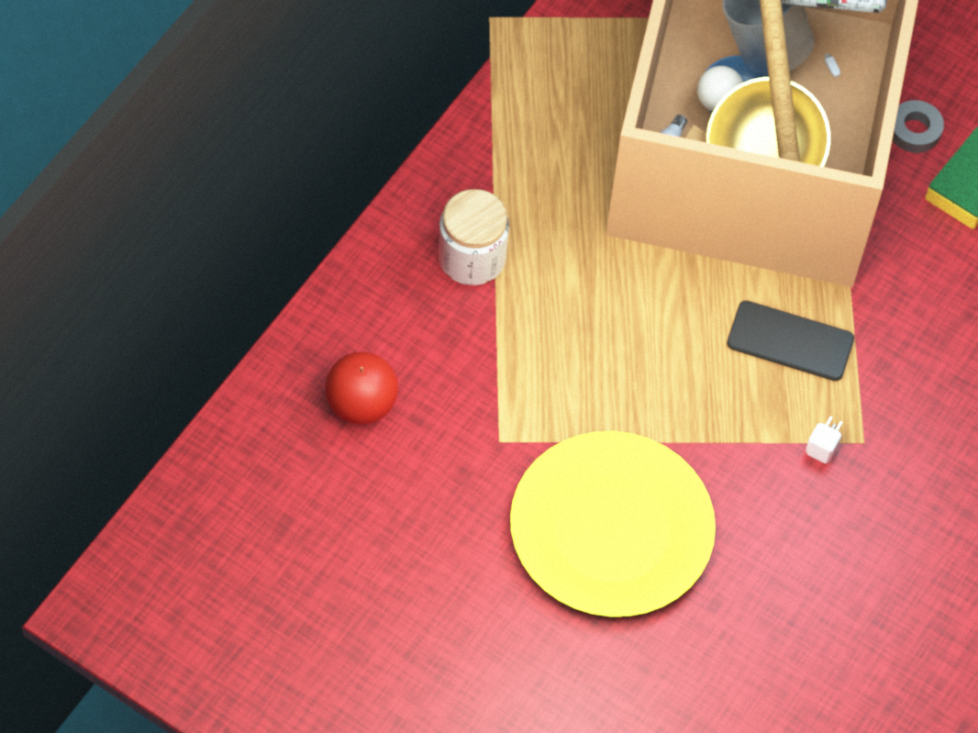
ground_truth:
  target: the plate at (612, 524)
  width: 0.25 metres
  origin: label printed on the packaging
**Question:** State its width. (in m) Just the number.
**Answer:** 0.25

